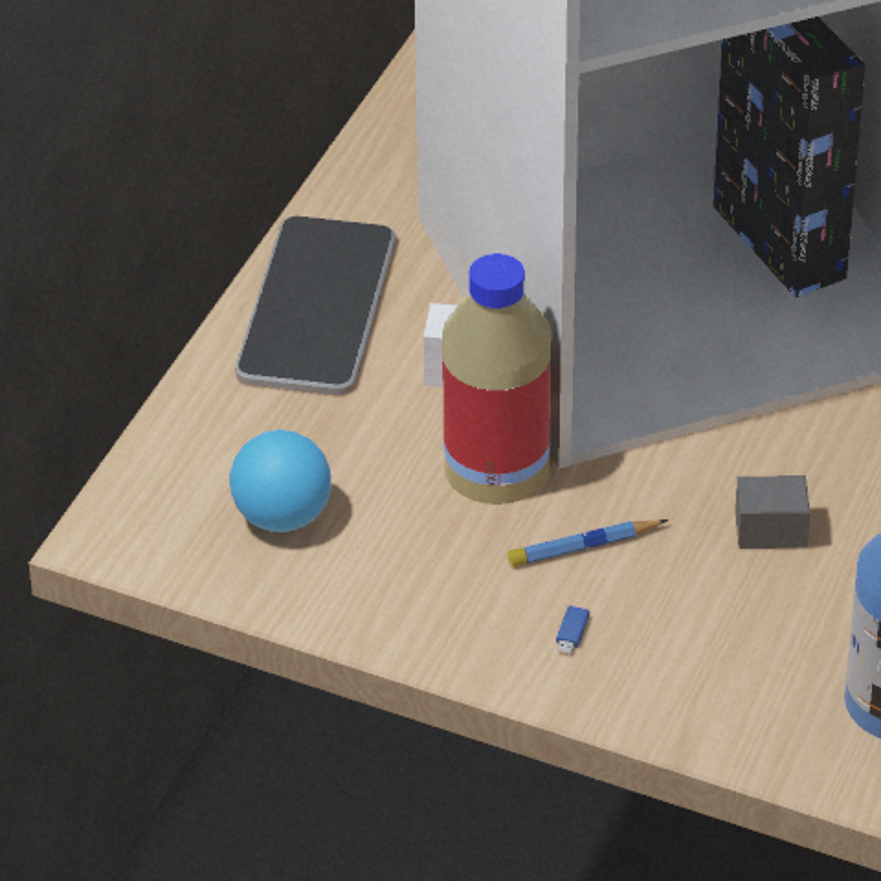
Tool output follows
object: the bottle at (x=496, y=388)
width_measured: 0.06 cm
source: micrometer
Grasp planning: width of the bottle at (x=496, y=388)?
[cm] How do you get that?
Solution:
0.06 cm can't be right, so I'll go by the picture.
Distance ≈ 206.9 cm
Edge pixels: (443, 379), (549, 379)
Span in pixels = 549 - 443 = 106 px
Focal length ≈ 3760 px
Actual span = distance * span in pixels / focal length = 206.9 * 106 / 3760 = 5.8 cm
